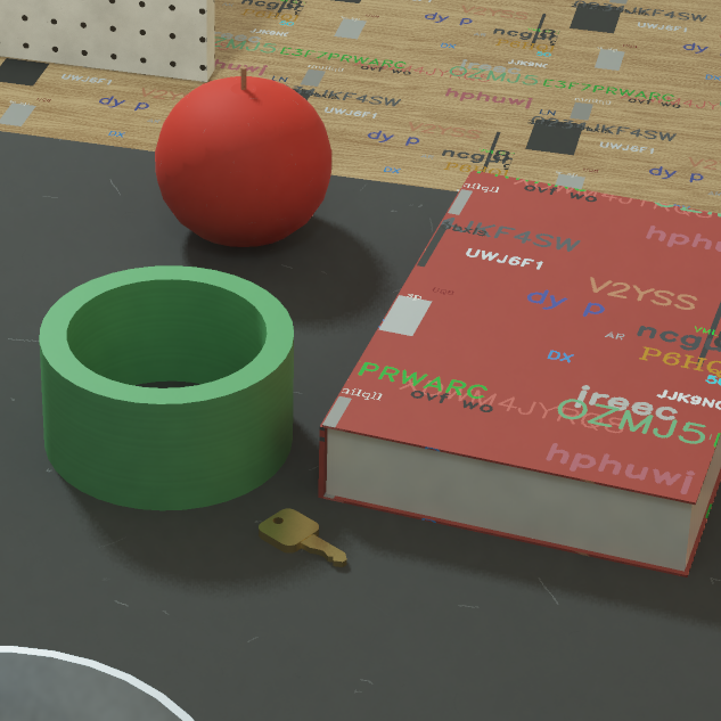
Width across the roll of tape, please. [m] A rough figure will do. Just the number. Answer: 0.09
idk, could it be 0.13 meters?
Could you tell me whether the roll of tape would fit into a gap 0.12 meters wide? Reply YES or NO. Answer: YES
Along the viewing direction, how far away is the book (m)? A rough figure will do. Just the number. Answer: 0.97
